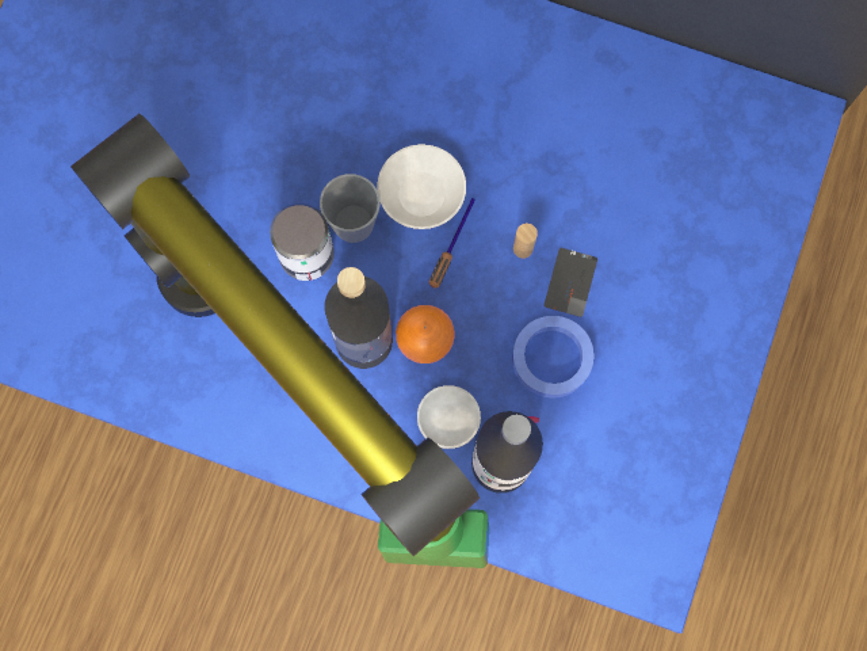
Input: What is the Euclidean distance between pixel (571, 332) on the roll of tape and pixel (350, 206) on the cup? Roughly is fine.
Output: around 0.3m
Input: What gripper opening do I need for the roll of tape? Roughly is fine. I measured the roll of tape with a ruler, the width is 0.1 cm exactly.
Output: I think there's been a mix-up: it looks like 0.1m, not 0.1 cm.
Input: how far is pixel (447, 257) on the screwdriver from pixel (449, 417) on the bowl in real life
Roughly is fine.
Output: around 0.2m
